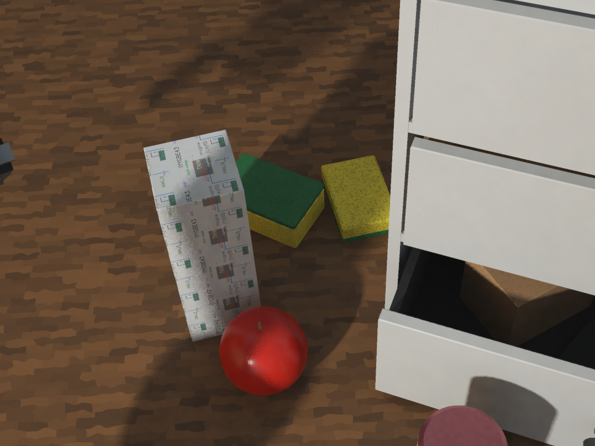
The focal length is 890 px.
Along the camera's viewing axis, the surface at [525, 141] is 0.606 m out.
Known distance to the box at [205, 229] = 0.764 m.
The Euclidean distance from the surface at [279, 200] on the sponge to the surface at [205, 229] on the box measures 0.199 m.
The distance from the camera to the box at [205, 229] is 0.764 m.
